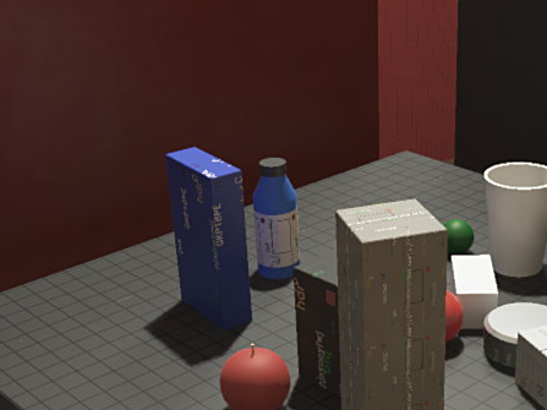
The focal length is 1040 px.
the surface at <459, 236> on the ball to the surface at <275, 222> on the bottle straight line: 9 in
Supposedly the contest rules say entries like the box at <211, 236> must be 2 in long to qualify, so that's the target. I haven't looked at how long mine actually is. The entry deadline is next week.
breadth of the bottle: 2 in
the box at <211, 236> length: 7 in
